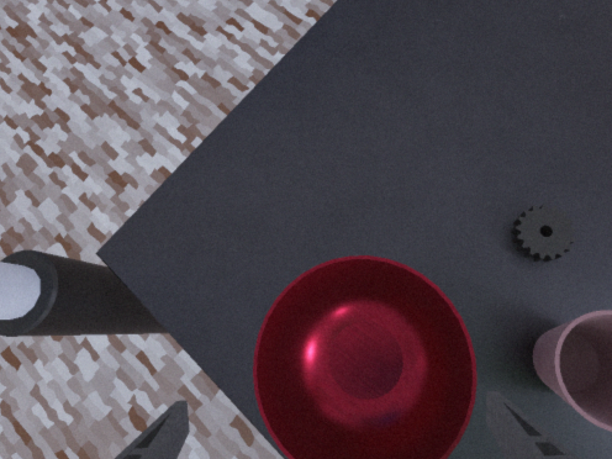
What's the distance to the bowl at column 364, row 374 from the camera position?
0.372 meters

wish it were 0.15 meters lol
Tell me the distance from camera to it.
0.372 meters

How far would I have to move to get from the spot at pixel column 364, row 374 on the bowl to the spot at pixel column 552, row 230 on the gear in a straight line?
0.215 meters

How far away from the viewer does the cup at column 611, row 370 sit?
0.32 meters

